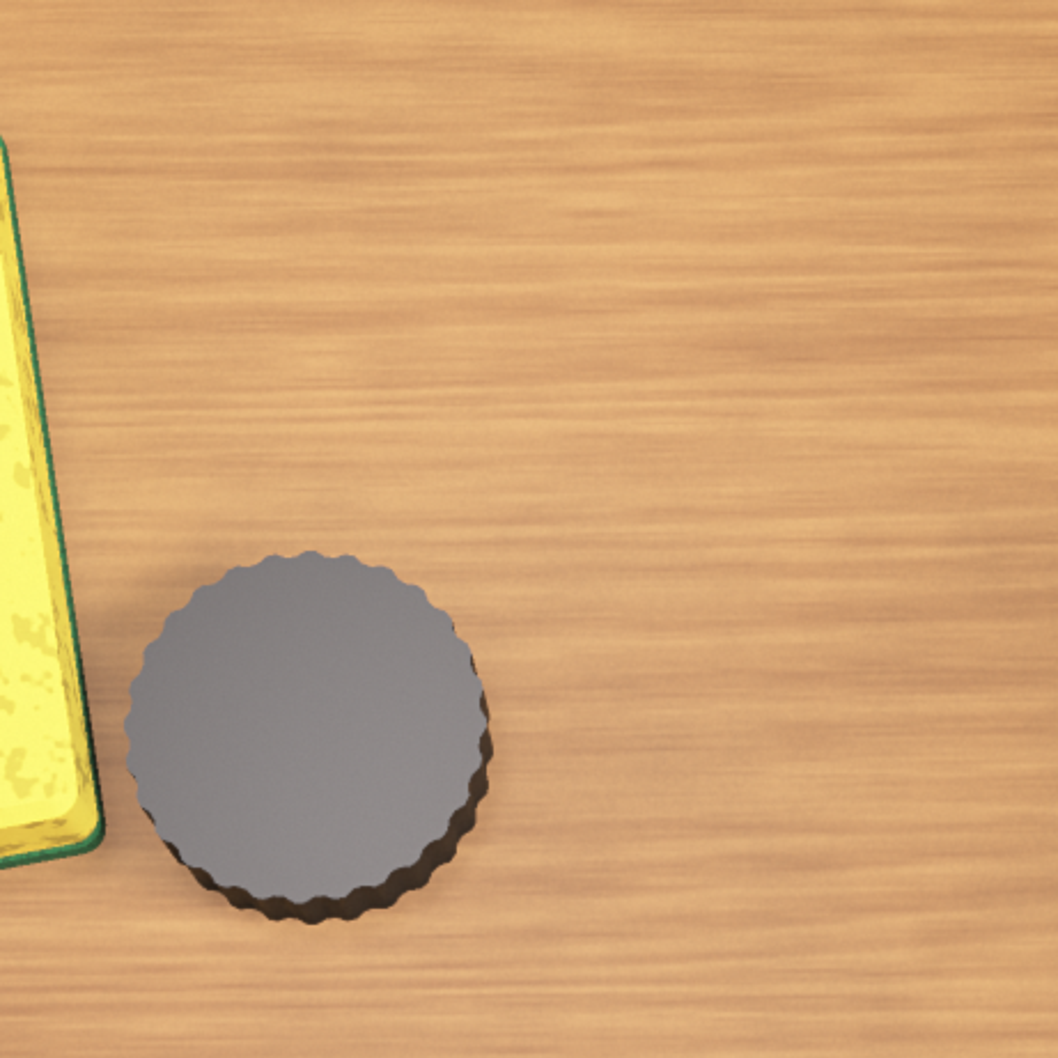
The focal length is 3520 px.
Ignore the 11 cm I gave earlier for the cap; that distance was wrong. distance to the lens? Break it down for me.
Real span ≈ 4.6 cm
Edges: (160, 833), (462, 640)
Apparent span = √((462 - 160)² + (833 - 640)²) = 358 px
Distance = focal length · real span / apparent span = 3520 · 4.6 / 358 = 45.2 cm
